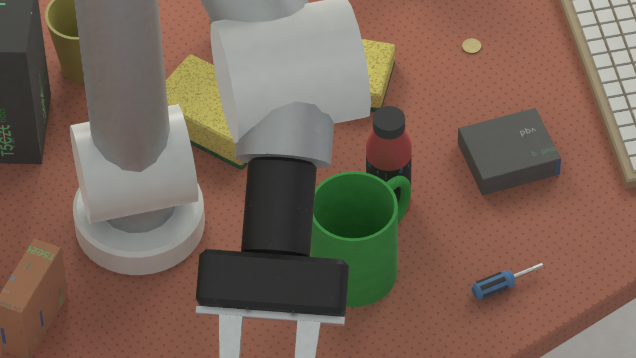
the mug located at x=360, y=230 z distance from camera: 275 cm.
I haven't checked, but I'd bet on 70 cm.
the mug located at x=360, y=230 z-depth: 275 cm.
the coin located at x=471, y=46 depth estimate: 291 cm.
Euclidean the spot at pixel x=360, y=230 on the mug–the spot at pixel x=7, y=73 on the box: 36 cm.
